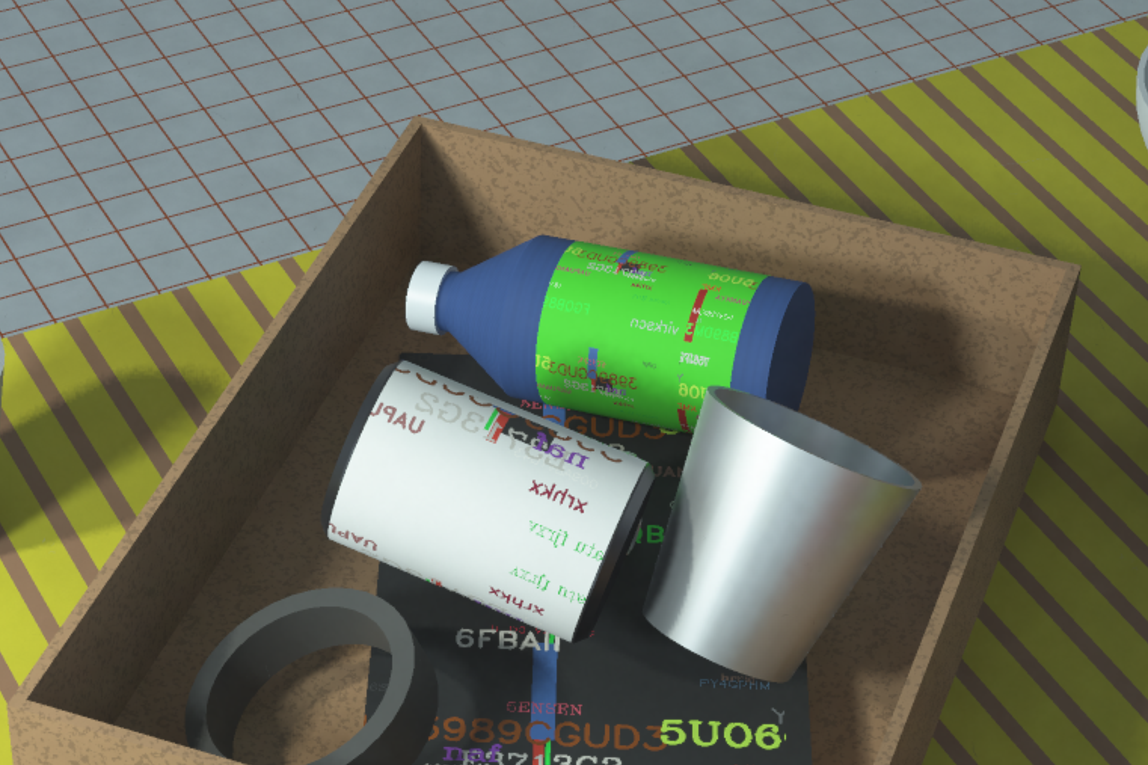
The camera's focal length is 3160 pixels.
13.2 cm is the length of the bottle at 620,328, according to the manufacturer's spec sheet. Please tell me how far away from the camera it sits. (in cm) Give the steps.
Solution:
Physical size: about 13.2 cm (from the question)
Opposite edges: (408, 296), (807, 368)
Size in pixels = sqrt((807 - 408)^2 + (368 - 296)^2) = 405 px
Distance from the camera = focal length * physical size / size in pixels = 3160 * 13.2 / 405 = 103.0 cm
